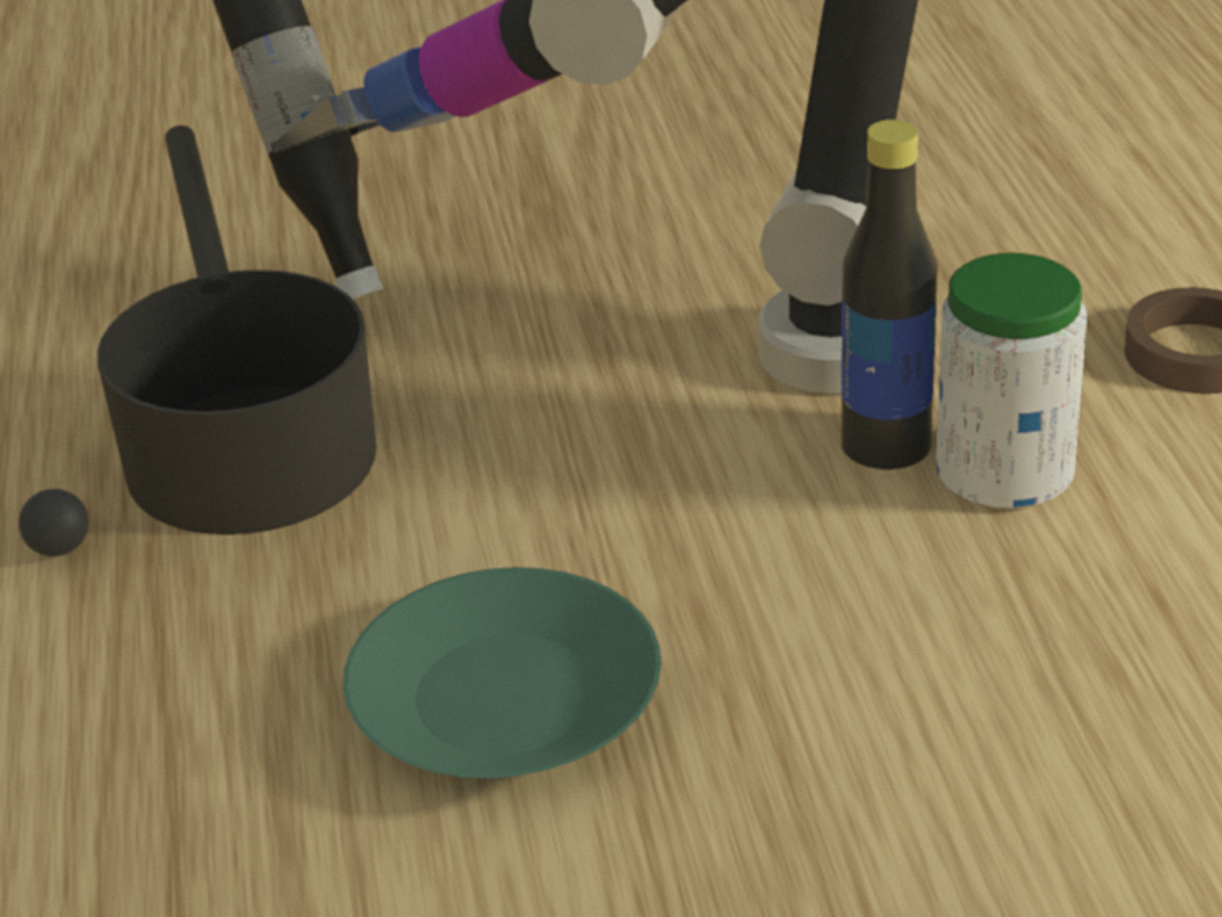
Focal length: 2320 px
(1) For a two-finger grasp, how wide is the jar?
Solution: I'd say 0.09 m.
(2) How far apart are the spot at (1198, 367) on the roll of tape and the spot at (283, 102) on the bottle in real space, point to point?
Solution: Around 0.66 m.
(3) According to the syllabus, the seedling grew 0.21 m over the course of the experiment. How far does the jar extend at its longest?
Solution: About 0.16 m.
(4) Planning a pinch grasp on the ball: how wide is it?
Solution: Looks like 0.04 m.
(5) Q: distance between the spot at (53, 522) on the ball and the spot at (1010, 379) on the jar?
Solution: It's about 0.59 m.
